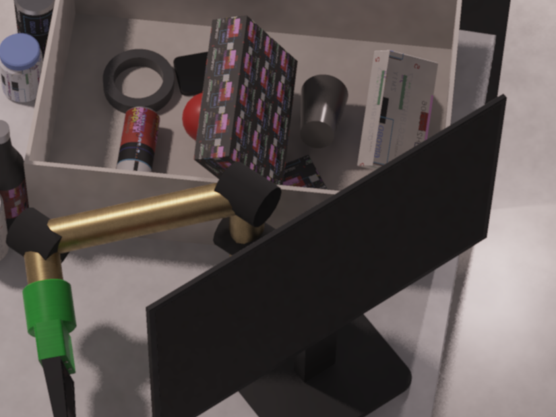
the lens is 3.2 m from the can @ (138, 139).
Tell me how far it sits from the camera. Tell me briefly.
3.2 m.

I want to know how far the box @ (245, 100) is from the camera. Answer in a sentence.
The camera is 3.11 m from the box @ (245, 100).

